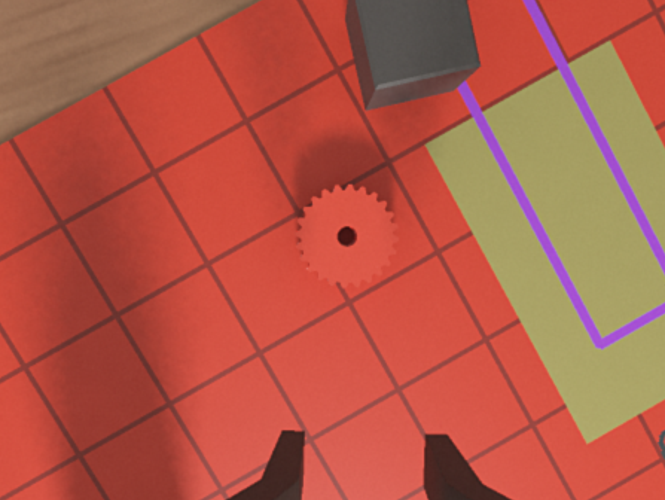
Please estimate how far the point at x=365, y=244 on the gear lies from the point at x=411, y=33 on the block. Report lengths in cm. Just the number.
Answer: 6.6
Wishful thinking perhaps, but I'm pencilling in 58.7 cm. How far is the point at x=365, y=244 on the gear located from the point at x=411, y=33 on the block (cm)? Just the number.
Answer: 6.6
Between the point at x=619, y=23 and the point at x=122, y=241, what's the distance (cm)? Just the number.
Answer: 19.1
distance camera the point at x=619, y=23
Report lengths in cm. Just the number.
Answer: 18.1
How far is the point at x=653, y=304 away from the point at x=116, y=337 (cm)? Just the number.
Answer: 19.3
